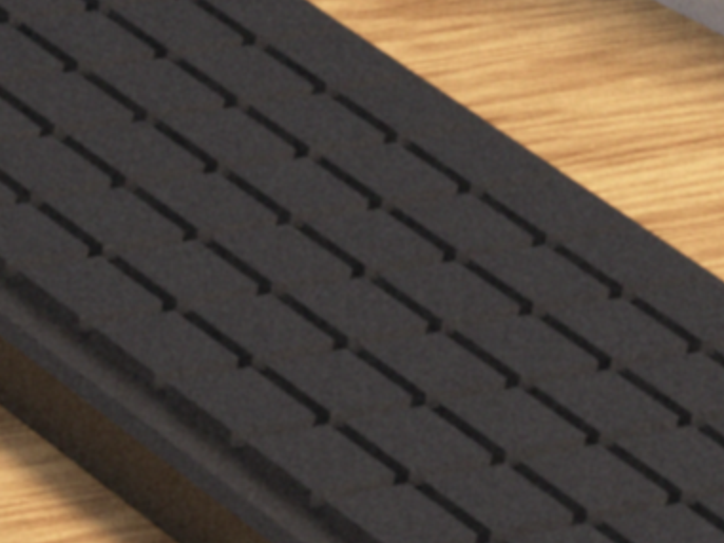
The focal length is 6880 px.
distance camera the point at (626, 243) Roughly 110.4 cm
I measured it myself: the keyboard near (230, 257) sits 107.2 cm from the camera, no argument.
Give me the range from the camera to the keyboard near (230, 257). 107.2 cm
